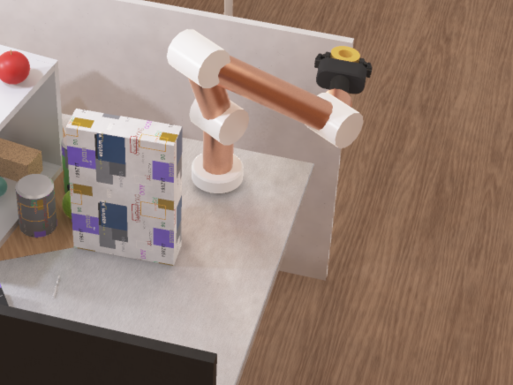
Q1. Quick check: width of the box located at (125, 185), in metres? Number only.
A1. 0.21

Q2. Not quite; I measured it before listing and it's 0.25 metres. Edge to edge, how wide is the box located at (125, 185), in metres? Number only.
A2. 0.25

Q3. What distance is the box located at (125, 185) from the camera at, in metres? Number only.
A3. 2.72

